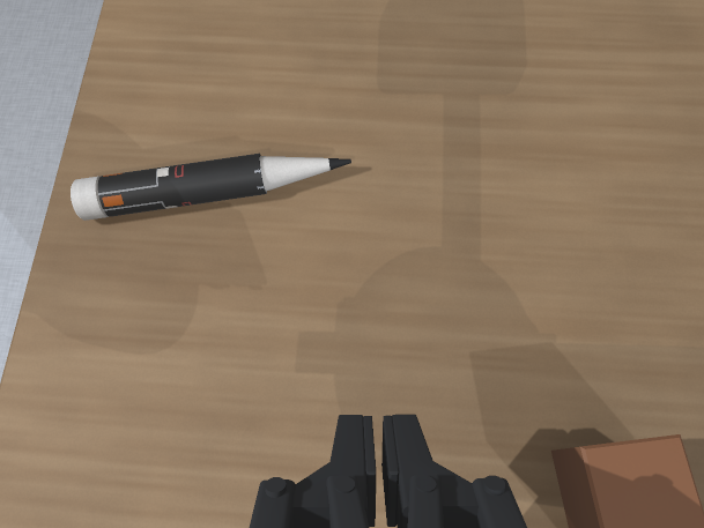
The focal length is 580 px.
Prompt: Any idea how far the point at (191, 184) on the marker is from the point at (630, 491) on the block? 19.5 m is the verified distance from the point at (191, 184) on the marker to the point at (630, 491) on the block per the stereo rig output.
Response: Roughly 19.5 cm. The 19.5 m figure must have the wrong number or unit.

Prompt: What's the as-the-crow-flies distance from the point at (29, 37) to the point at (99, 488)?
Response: 135.6 cm

